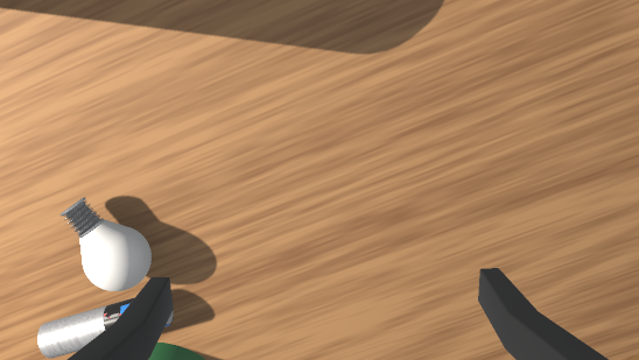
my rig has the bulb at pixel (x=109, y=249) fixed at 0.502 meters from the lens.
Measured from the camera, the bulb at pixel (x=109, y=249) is 0.502 meters away.
